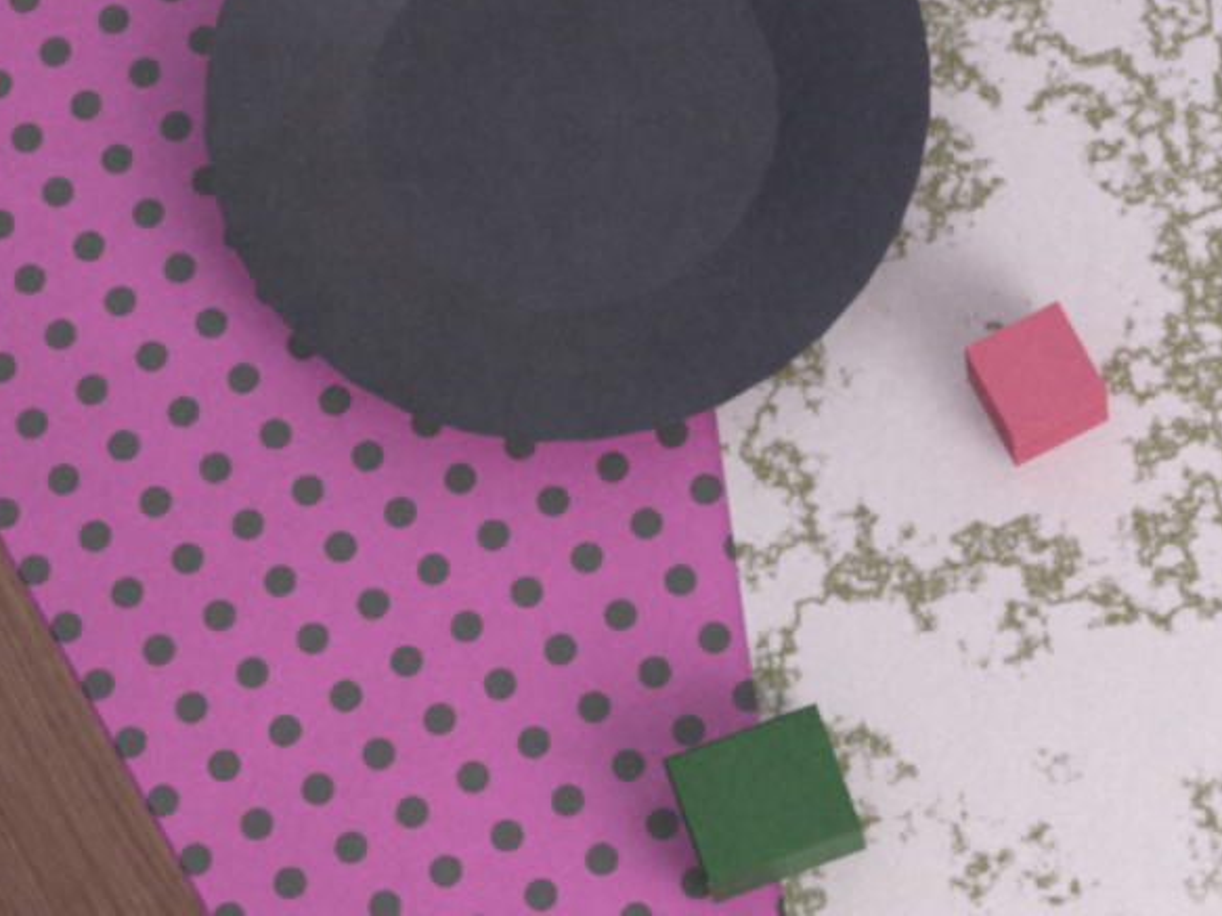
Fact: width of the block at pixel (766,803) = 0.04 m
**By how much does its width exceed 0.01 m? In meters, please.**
0.03 m

